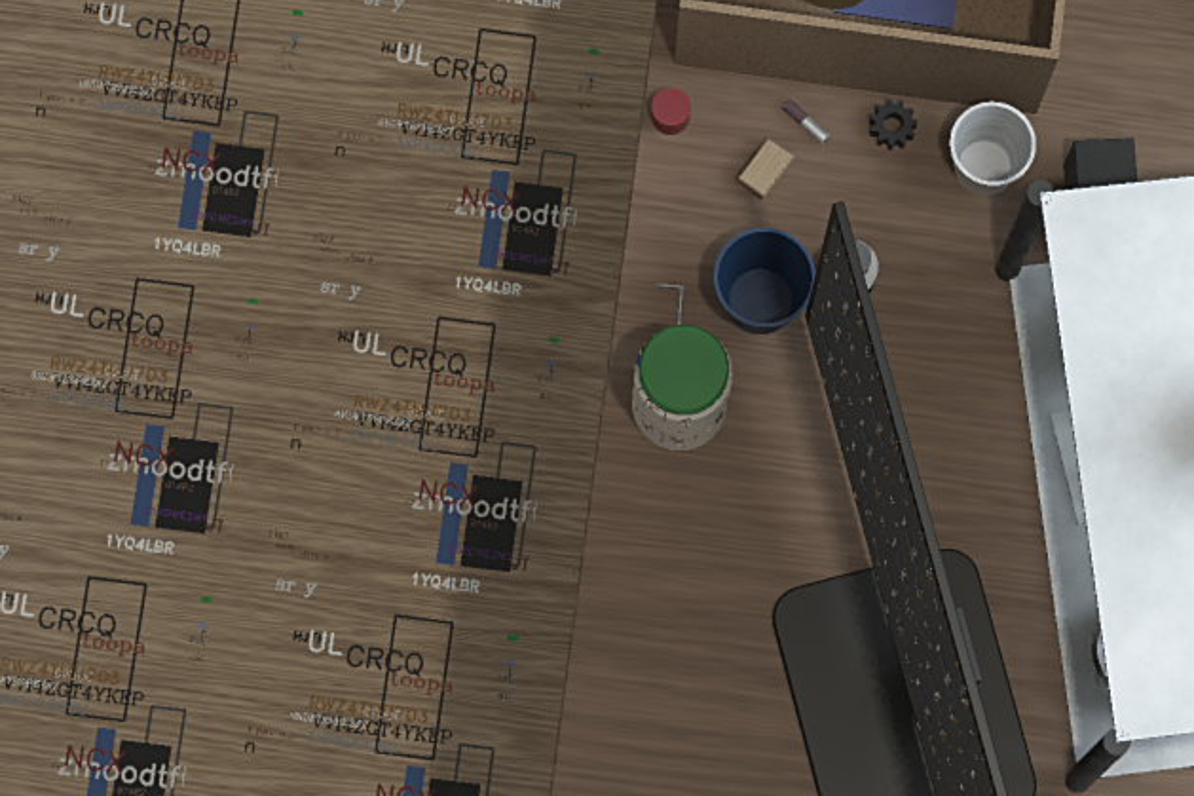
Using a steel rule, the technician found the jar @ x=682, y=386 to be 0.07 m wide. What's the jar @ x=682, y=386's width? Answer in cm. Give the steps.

True size = 7.0 cm (your figure)
Answer: 7.0 cm
